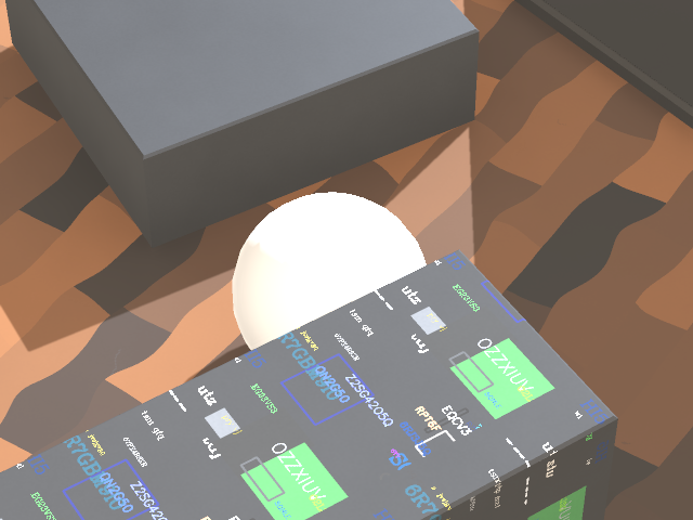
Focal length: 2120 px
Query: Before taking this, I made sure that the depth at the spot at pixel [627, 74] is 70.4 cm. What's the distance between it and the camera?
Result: 70.4 cm
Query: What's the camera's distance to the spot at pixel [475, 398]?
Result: 49.3 cm
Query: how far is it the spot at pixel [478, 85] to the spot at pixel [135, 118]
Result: 12.9 cm
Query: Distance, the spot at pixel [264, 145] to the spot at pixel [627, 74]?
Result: 13.3 cm
